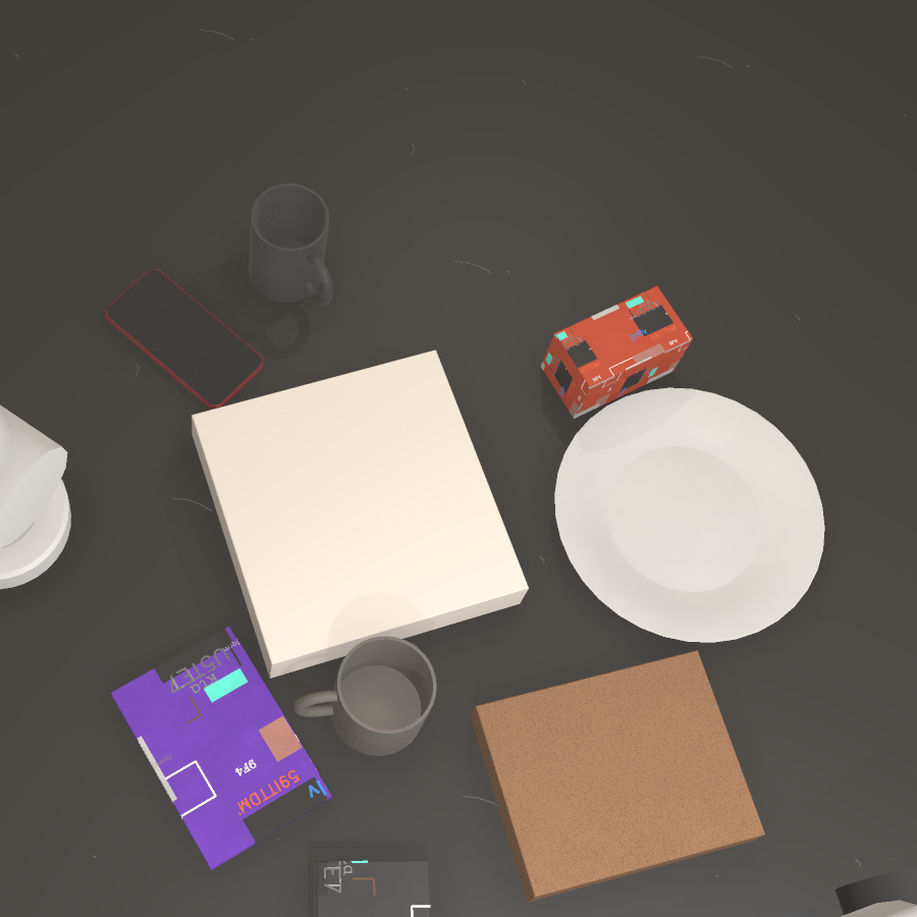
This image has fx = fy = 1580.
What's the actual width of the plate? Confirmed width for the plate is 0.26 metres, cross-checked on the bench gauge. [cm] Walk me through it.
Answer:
True size = 26.0 cm (from the question)
No estimate is needed, so the answer is 26.0 cm.
